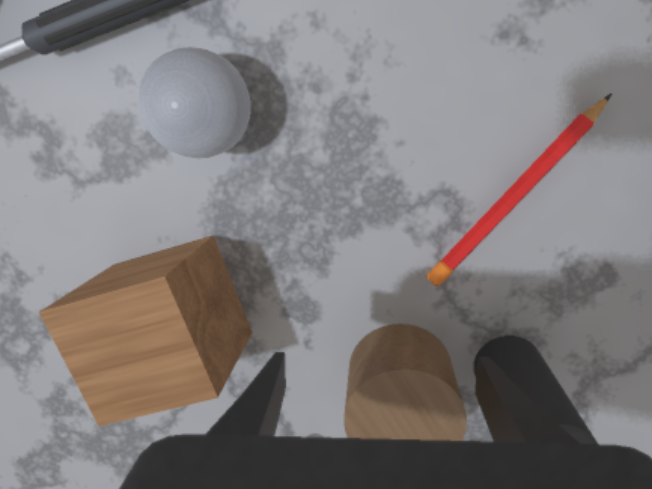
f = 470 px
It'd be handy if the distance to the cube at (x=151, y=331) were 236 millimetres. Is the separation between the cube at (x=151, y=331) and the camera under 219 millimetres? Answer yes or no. yes
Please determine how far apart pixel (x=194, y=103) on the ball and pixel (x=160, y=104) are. 12 millimetres
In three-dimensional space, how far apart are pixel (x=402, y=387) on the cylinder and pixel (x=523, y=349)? 59 millimetres
